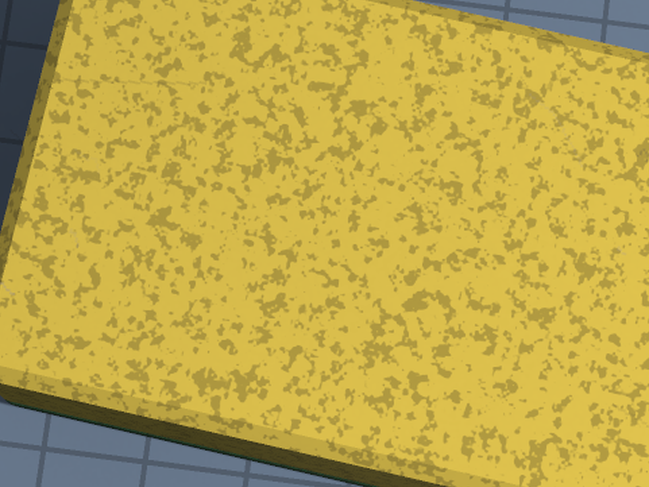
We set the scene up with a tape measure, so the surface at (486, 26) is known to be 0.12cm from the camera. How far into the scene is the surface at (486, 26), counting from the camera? Roughly 30.6cm. The 0.12cm figure must have the wrong number or unit.
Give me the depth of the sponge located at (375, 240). 30.1cm
